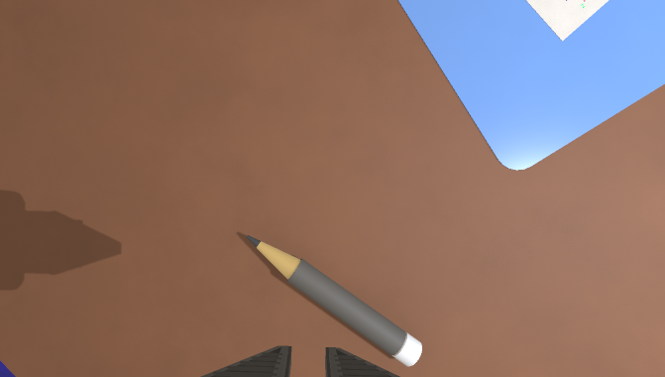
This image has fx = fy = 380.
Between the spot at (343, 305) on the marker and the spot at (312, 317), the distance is 1.2 inches.
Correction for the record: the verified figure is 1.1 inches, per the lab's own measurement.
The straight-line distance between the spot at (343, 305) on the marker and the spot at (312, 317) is 1.1 inches.
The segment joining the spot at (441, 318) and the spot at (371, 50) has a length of 6.7 inches.
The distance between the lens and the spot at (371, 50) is 9.1 inches.
